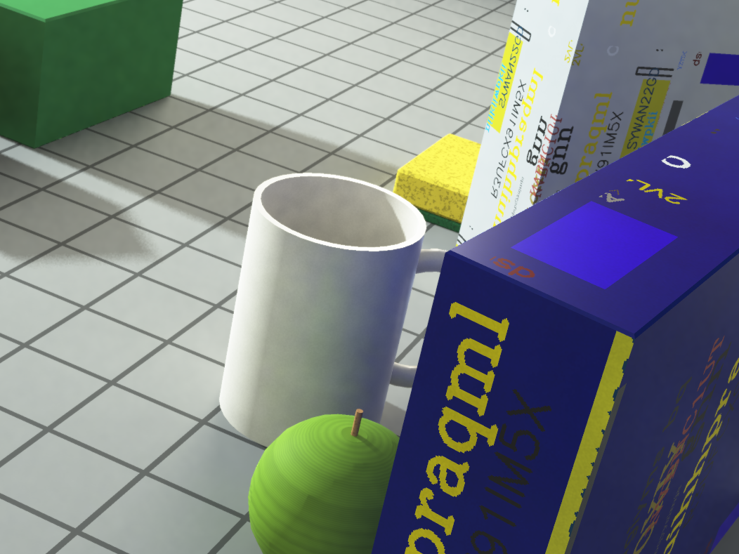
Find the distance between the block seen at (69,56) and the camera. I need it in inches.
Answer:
31.1 inches
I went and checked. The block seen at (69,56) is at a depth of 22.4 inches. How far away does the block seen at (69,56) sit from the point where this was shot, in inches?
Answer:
22.4 inches
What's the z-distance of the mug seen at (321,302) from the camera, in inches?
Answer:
15.1 inches
